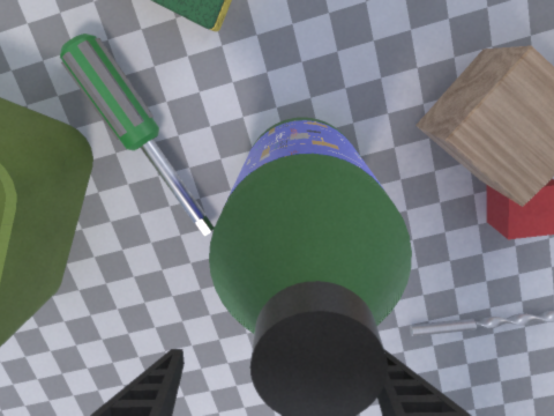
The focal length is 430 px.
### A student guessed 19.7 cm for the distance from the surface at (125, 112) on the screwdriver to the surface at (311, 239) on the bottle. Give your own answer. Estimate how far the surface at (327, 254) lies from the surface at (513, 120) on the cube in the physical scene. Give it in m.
roughly 0.135 m

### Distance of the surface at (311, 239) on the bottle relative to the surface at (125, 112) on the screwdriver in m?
Estimated: 0.157 m.

